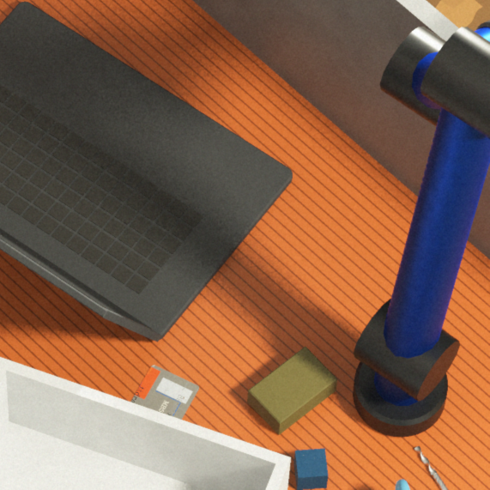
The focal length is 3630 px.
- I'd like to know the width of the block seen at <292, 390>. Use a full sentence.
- The span of the block seen at <292, 390> from edge to edge is 0.05 m.
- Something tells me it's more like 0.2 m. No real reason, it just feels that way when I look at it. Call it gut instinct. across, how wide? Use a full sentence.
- The width of the block seen at <292, 390> is 0.05 m.
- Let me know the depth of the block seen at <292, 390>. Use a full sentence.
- The distance between the lens and the block seen at <292, 390> is 3.61 m.
